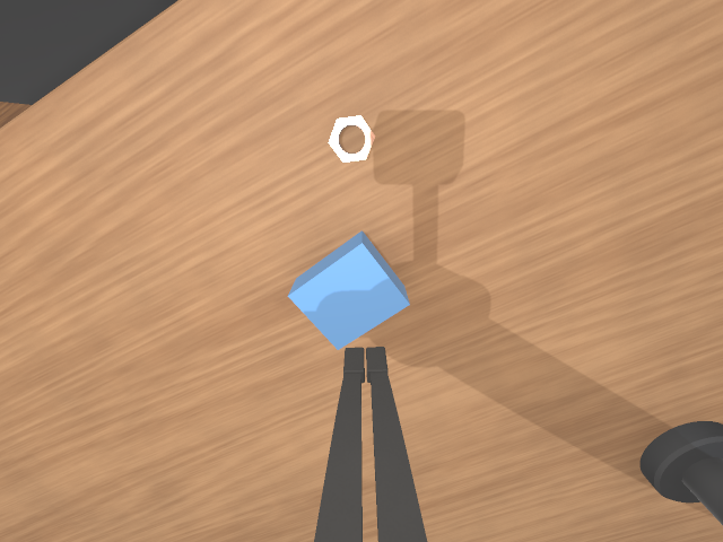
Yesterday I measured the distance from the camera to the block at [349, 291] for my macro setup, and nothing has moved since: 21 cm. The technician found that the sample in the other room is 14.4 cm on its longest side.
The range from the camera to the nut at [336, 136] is 19 cm.
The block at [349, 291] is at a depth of 21 cm.
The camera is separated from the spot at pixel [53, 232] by 22.6 cm.
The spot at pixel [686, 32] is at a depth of 18.2 cm.
